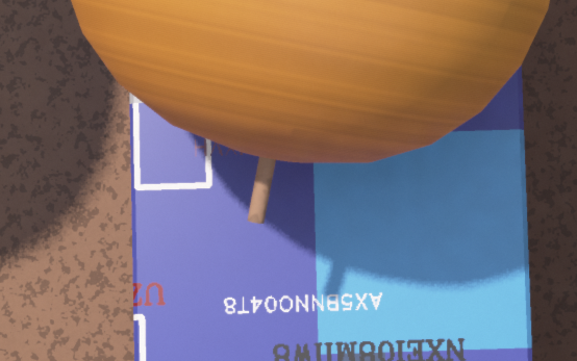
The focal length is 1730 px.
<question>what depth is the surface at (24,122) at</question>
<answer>roughly 37.2 cm</answer>
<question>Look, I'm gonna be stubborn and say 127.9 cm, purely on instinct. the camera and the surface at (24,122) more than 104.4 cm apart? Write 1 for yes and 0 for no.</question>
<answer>0</answer>
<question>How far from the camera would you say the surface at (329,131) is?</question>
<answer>roughly 23.5 cm</answer>
